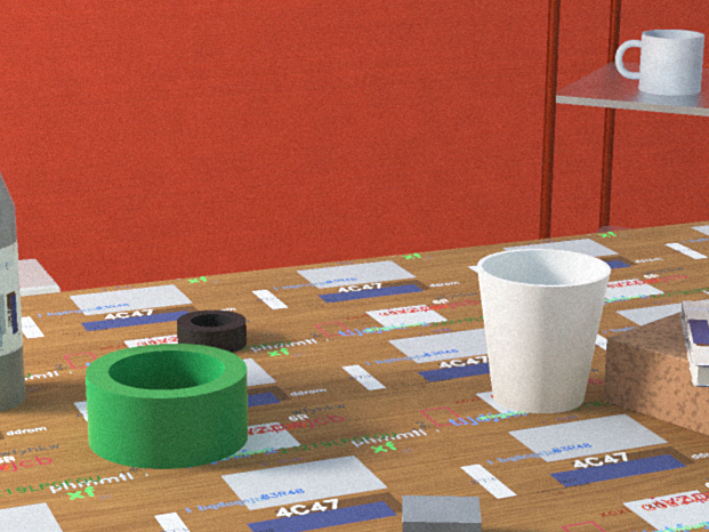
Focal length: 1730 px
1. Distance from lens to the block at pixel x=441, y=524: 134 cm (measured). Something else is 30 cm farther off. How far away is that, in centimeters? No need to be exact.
164 cm
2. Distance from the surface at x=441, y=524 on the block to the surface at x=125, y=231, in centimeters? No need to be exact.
around 360 cm
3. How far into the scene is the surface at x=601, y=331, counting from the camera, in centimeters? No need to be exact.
around 187 cm
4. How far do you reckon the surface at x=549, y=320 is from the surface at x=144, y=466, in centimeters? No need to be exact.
around 39 cm
